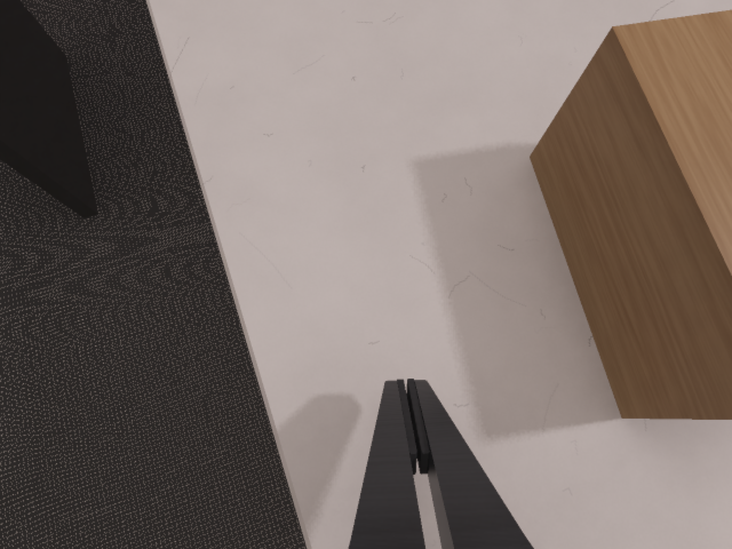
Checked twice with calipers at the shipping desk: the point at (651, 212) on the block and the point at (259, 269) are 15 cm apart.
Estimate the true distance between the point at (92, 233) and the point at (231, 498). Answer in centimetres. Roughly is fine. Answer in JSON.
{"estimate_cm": 80}

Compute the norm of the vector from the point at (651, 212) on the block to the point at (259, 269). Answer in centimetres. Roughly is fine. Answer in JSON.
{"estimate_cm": 15}

